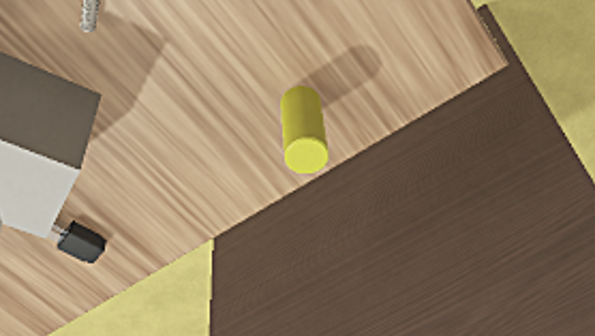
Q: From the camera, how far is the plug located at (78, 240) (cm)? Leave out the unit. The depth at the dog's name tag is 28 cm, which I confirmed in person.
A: 48
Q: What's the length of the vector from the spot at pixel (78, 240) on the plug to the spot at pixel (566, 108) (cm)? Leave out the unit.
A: 104
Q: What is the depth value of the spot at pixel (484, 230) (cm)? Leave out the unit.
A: 87.5
